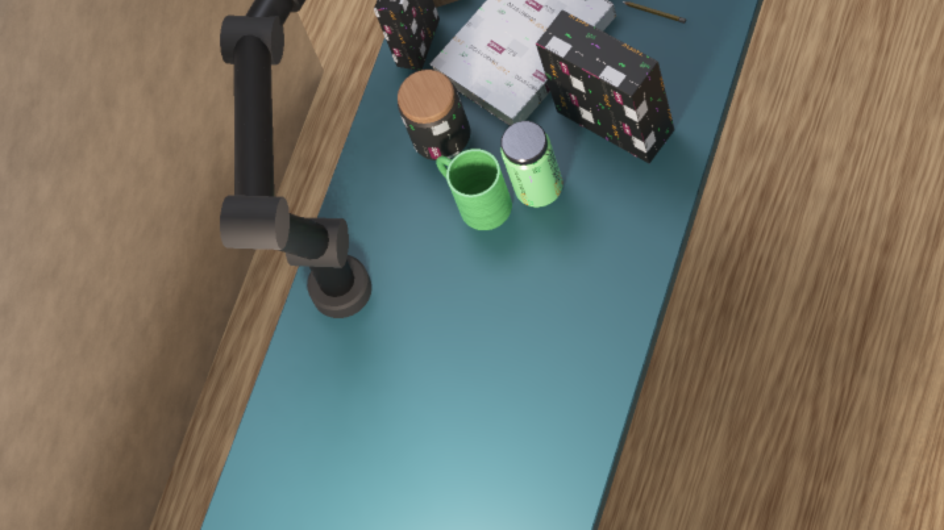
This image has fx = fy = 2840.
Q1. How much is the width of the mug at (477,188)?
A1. 0.07m.

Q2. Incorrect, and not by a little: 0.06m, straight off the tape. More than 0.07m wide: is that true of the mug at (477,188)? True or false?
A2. False.

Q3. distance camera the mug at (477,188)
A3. 3.33m.

